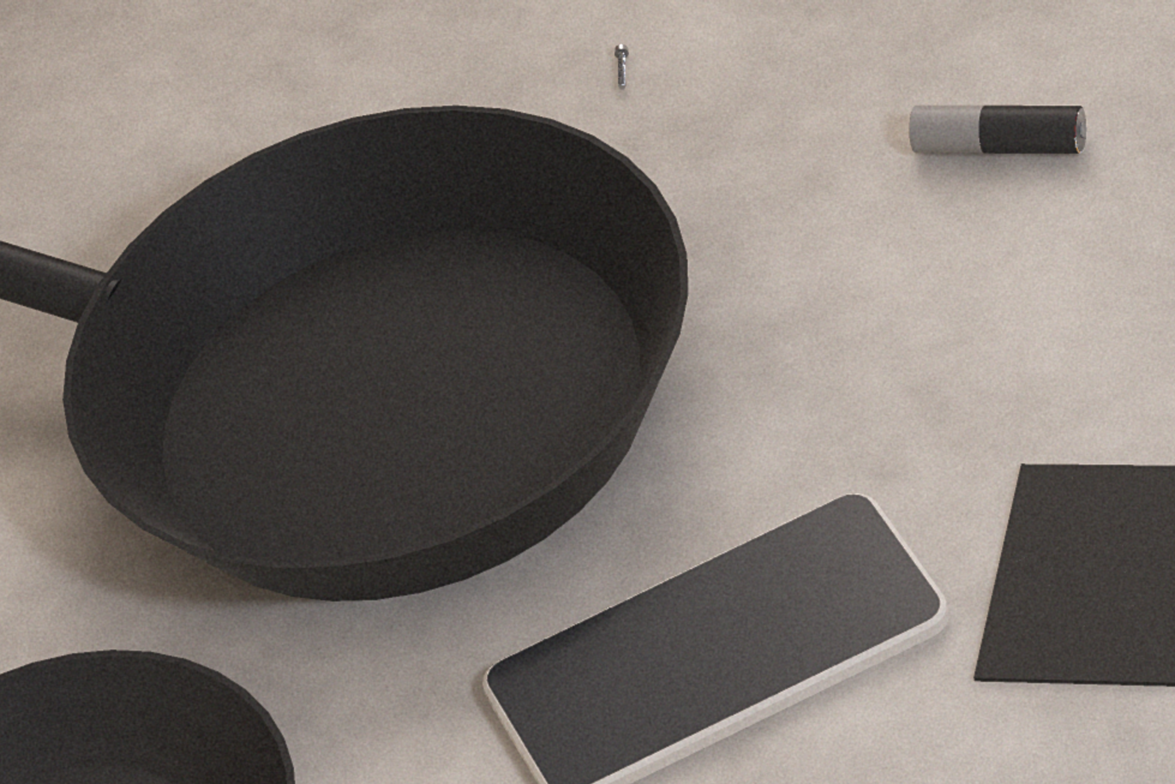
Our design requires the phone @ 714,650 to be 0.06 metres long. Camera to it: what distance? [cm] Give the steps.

Physical span ~ 15.7 cm
Opposite edges: (515, 745), (913, 552)
Span in the image = sqrt((913 - 515)**2 + (745 - 552)**2) = 442 px
Focal length ~ 5120 px
Depth = focal length * physical span / span in the image = 5120 * 15.7 / 442 = 181.9 cm
